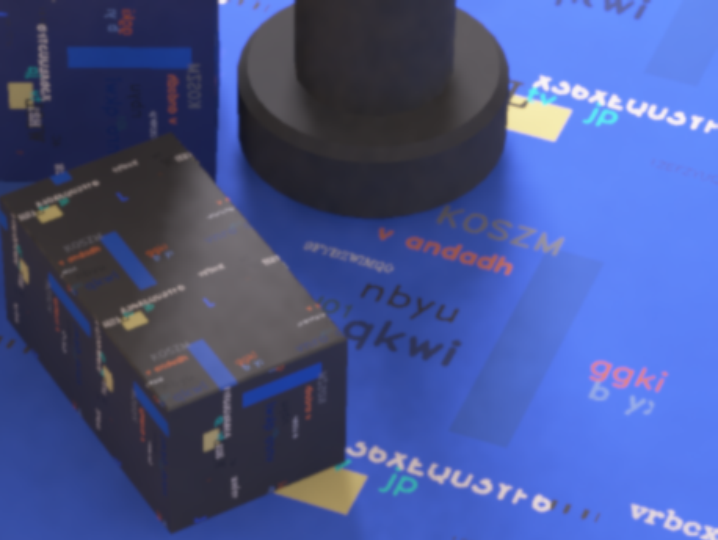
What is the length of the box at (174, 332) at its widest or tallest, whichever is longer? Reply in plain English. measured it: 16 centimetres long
16 centimetres end to end.
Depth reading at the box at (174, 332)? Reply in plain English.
That's 150 centimetres.
